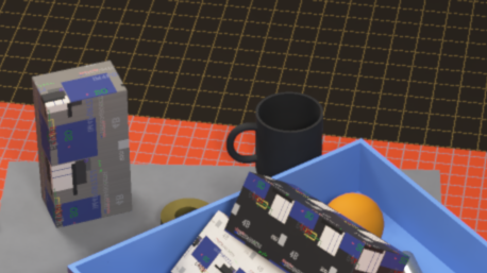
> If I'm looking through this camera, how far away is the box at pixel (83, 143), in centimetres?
241 centimeters
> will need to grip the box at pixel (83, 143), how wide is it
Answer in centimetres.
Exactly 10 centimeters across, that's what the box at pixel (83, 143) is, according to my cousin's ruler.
10 centimeters
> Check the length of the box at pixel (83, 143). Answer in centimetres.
18 centimeters
